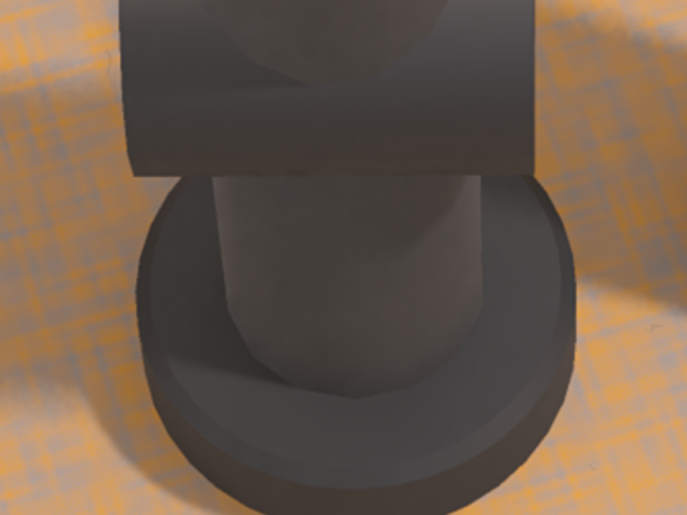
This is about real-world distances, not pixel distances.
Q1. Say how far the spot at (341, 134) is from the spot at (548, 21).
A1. Approximately 0.24 metres

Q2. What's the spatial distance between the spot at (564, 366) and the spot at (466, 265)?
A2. Approximately 0.05 metres

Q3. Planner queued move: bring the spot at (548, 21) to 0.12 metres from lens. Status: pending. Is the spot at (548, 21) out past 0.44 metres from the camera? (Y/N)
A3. Y

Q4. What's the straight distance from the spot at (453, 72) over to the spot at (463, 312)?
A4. Approximately 0.16 metres

